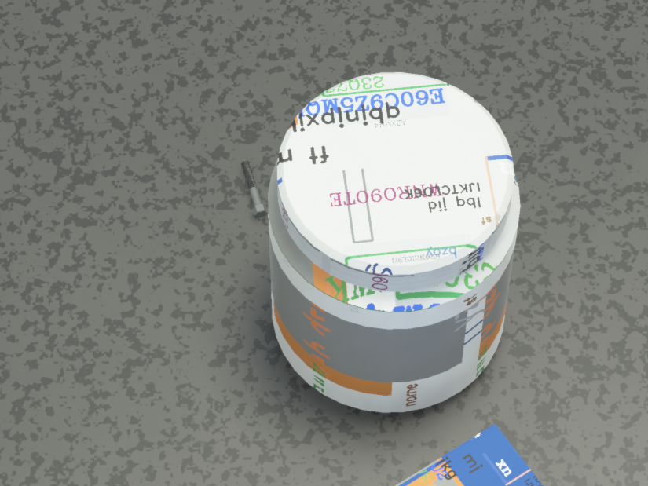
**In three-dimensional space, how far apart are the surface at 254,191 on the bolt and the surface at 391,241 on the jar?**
~130 mm

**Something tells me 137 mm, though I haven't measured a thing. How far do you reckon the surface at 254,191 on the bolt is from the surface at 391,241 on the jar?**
~130 mm

